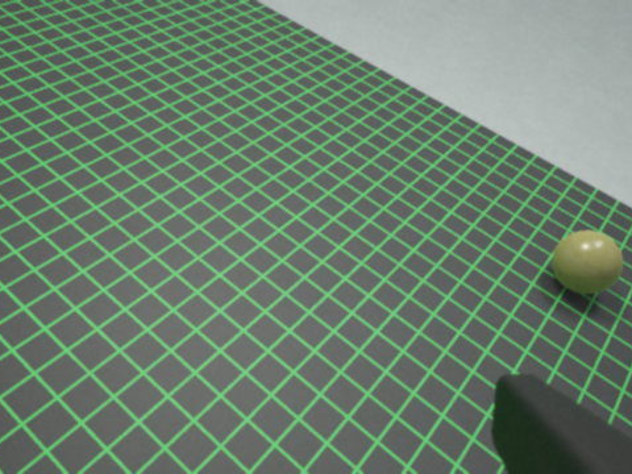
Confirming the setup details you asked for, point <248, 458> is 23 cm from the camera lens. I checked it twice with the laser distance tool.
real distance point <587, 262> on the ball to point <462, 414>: 11.4 cm.
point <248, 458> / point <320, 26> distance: 162.4 cm.
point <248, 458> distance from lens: 23 cm.
